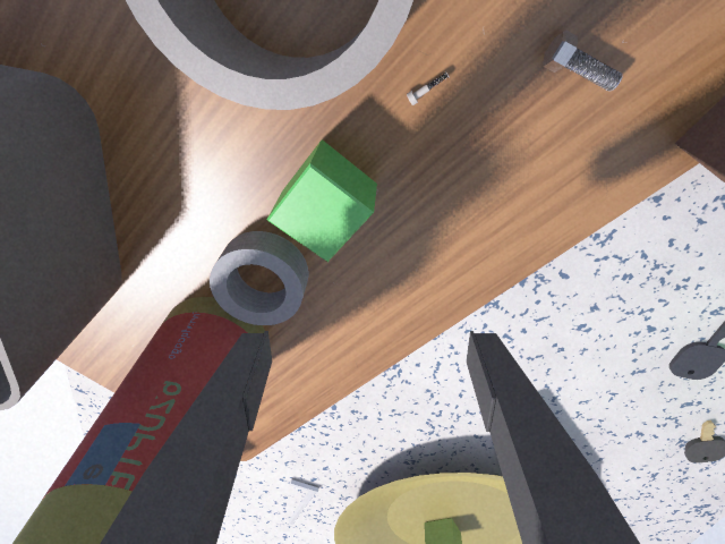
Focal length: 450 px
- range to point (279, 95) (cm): 15.5
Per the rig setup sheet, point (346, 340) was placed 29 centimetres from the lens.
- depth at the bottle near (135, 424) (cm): 19.9
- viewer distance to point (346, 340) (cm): 29
